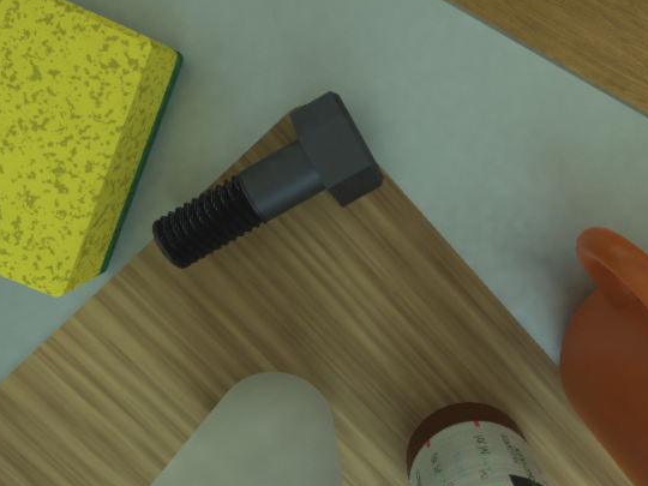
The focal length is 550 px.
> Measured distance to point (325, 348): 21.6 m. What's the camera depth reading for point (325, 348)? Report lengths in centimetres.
I think there's been a mix-up: it looks like 21.6 centimeters, not 21.6 m.
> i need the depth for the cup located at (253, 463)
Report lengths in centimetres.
approx. 14.4 centimeters
